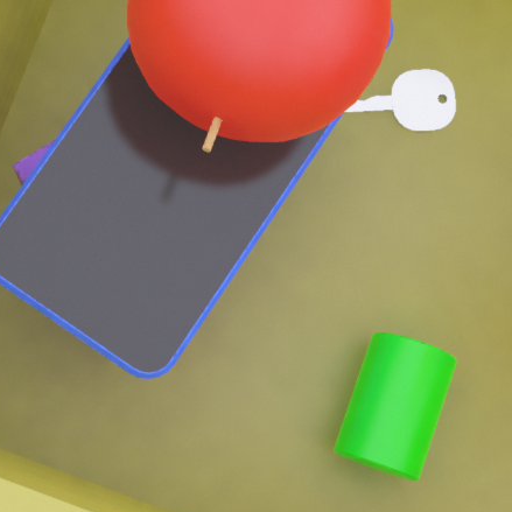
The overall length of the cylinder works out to 5 cm.
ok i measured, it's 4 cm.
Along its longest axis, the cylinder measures 4 cm.
